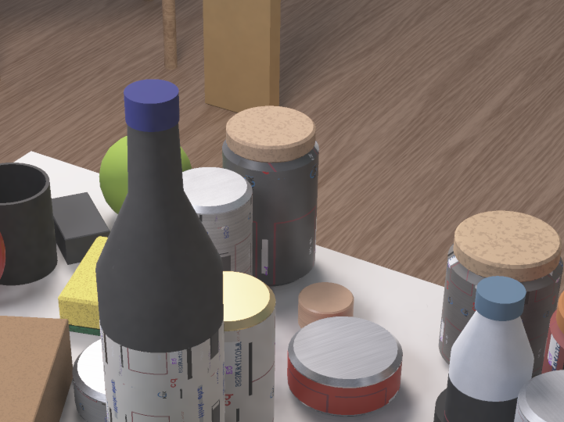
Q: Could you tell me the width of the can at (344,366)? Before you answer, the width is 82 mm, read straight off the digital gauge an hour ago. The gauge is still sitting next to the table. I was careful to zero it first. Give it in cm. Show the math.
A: Real span ≈ 8.2 cm, as given
No estimate is needed, so the answer is 8.2 cm.
